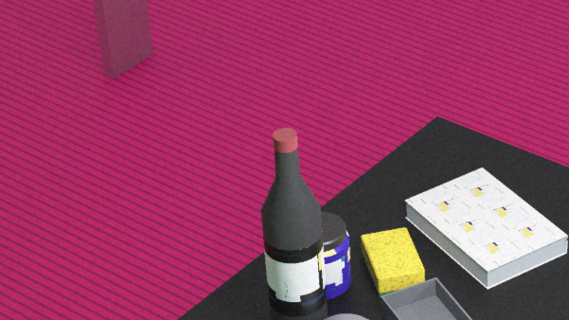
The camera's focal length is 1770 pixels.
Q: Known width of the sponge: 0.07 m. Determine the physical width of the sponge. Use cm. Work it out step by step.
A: Real size ≈ 7.0 cm, as given
No estimate is needed, so the answer is 7.0 cm.
